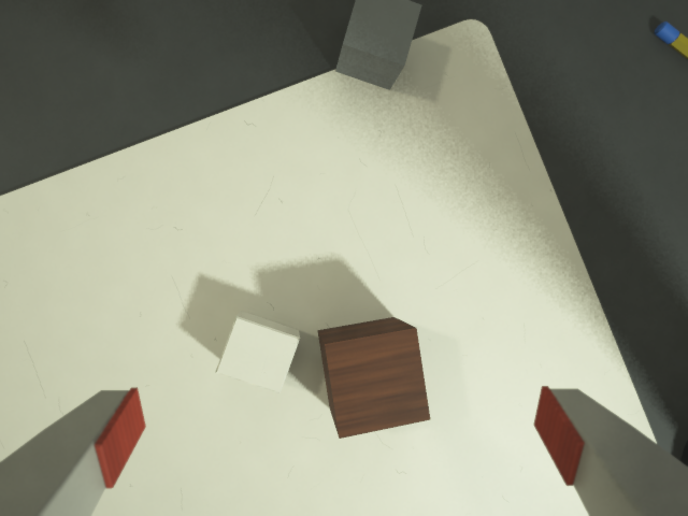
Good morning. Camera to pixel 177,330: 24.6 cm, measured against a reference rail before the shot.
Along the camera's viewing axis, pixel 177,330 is 24.6 cm out.
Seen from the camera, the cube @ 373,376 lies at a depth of 21.5 cm.
